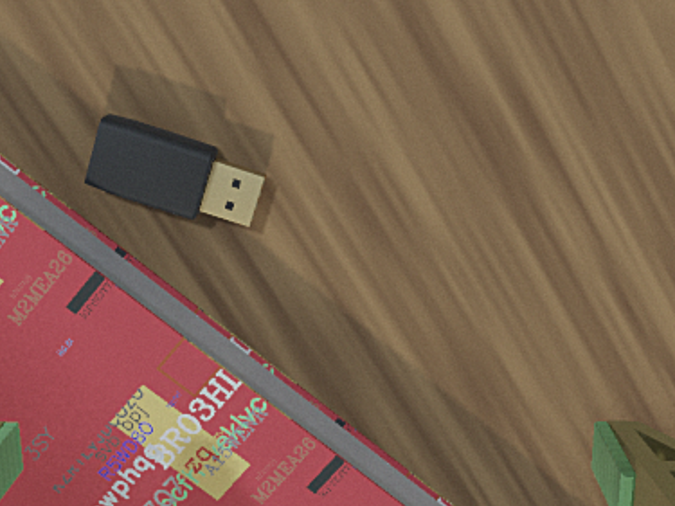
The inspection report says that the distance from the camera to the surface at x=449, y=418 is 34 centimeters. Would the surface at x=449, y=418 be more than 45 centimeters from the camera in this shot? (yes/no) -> No.
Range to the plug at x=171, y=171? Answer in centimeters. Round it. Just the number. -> 31
